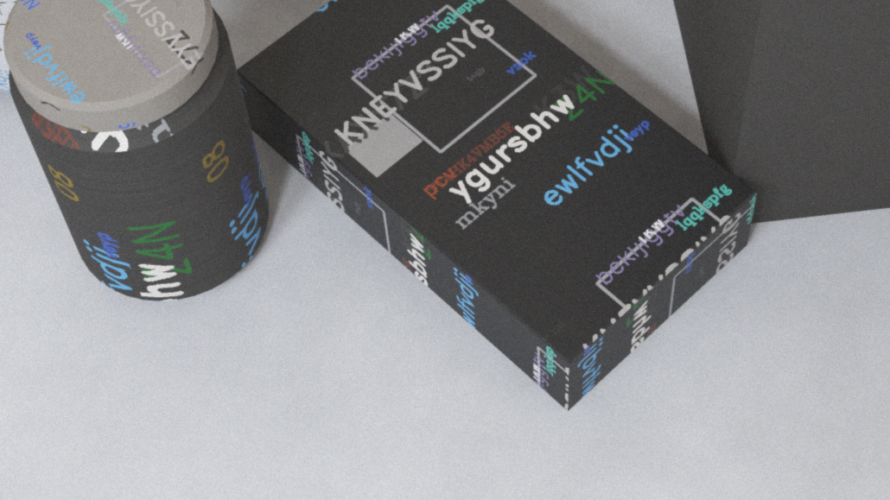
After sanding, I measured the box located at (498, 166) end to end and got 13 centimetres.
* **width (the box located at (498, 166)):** 7.4 centimetres.
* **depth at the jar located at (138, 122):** 39.4 centimetres.
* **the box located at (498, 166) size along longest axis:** 13 centimetres.
